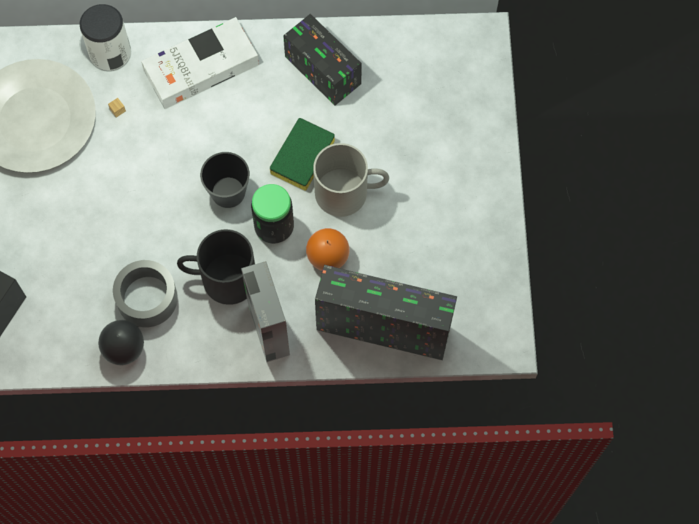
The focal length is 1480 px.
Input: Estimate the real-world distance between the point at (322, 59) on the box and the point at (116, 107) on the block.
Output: About 1.2ft.
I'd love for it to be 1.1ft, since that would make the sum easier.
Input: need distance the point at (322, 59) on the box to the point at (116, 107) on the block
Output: About 1.2ft.
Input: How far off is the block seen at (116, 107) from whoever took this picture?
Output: About 8.4ft.
